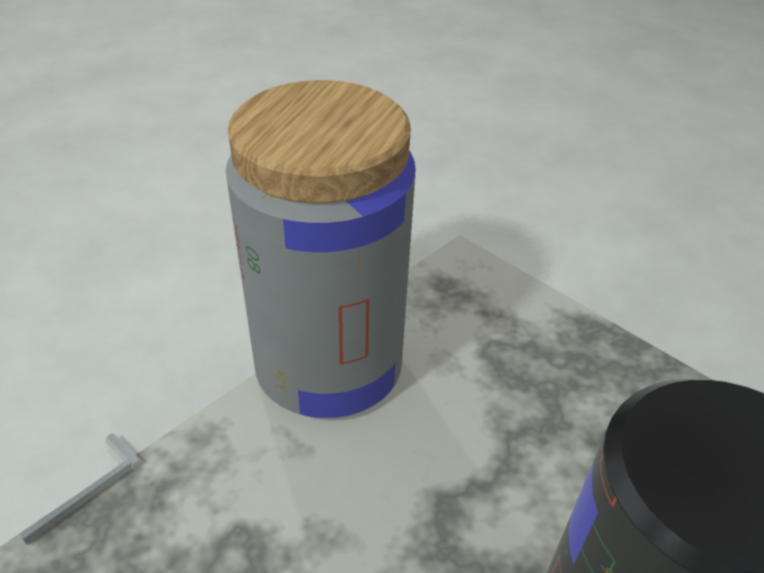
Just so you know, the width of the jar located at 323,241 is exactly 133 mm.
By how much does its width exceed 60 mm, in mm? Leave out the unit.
73
